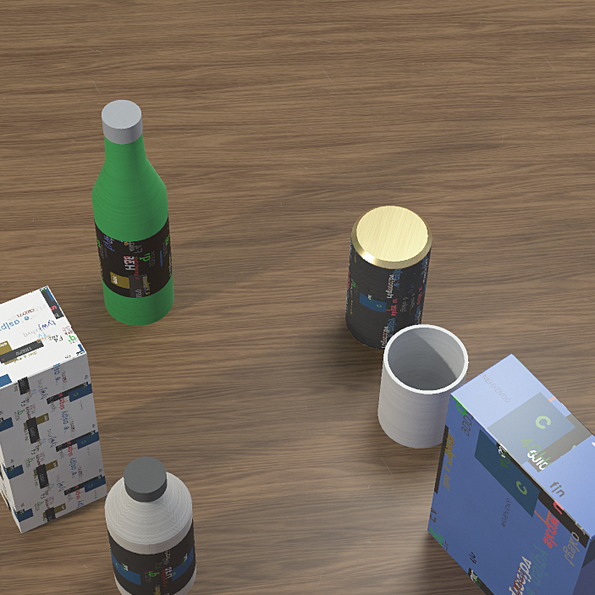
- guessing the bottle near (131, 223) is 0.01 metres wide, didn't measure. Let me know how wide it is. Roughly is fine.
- 0.06 metres or so.
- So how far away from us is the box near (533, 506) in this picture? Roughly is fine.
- Maybe 1.14 metres.
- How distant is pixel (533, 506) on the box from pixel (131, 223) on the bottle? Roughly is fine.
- Close to 0.4 metres.
